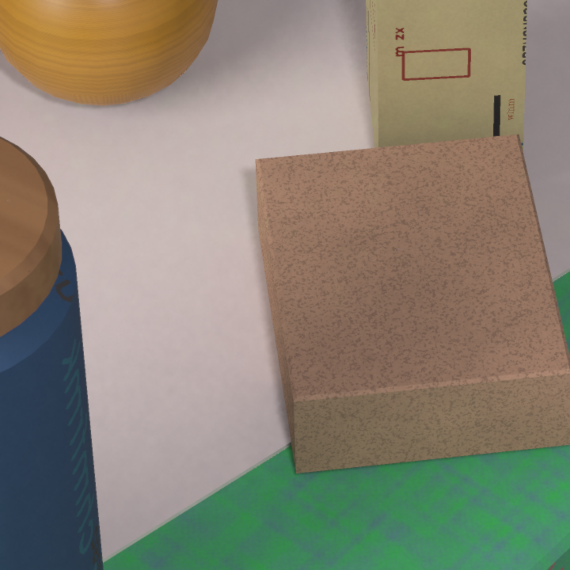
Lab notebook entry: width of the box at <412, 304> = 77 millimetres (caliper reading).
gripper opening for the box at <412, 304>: 77 millimetres
